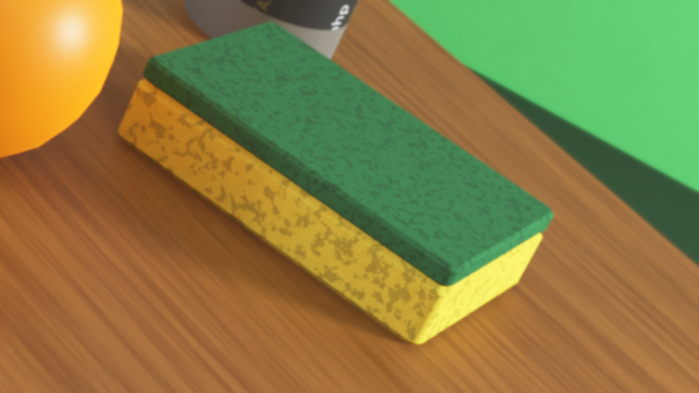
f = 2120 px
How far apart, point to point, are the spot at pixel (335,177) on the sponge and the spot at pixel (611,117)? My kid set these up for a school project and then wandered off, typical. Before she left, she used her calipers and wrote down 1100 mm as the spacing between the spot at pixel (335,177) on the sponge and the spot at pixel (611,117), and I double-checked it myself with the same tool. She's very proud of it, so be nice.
You said it's 1100 mm.

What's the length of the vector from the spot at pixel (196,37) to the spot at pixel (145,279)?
It comes to 159 mm.

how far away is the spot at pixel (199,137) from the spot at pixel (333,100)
It comes to 50 mm.

